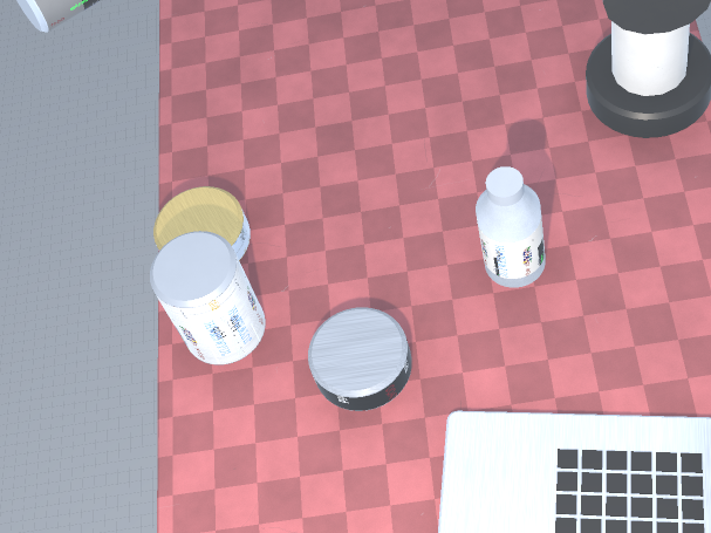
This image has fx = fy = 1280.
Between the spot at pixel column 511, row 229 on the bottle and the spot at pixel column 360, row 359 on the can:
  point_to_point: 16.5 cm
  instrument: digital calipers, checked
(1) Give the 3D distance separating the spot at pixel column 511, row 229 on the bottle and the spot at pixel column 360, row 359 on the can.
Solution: 16.5 cm
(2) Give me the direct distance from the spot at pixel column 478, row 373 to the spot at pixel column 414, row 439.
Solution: Roughly 8 cm
